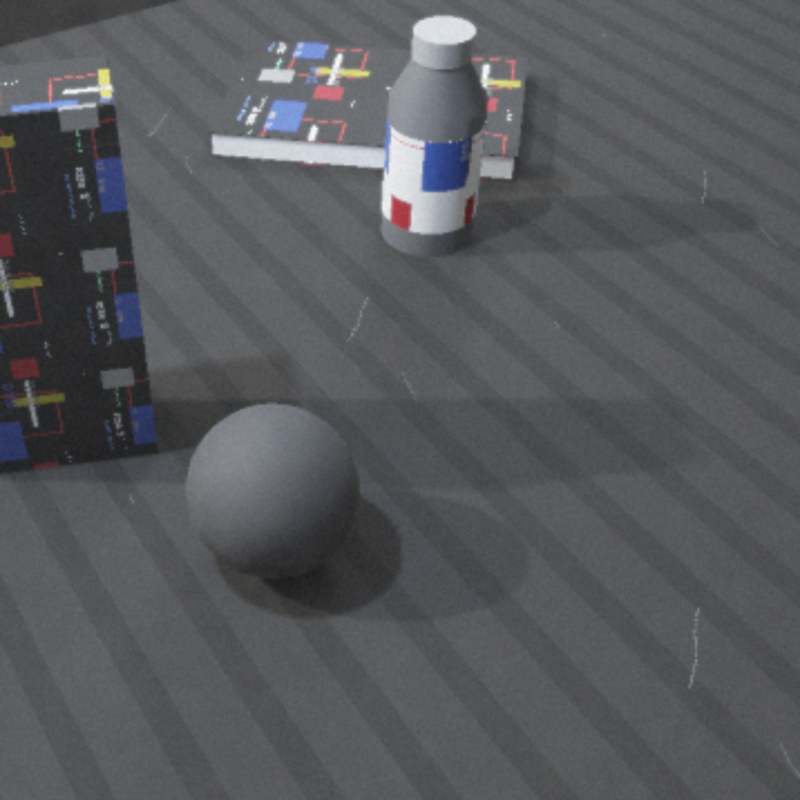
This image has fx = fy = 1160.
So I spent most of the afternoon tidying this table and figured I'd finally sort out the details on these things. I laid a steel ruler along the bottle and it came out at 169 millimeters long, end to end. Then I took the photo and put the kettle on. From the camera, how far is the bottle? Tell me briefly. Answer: 806 millimeters from the camera.
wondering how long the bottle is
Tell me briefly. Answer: According to the information above, 169 millimeters.
